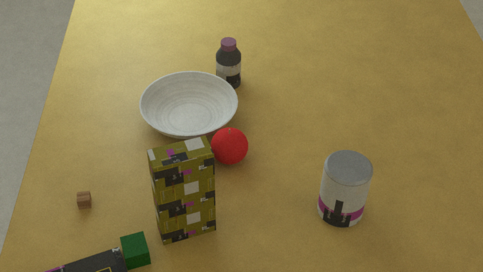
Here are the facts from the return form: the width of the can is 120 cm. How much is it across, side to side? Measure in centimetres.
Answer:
It looks closer to 7.1 cm, so I'd double-check that 120 cm.
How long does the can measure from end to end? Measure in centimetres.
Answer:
About 12.5 cm
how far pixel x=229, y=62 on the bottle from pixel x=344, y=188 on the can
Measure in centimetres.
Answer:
About 38.3 cm
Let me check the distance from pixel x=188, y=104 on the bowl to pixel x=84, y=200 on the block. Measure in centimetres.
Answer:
About 29.6 cm
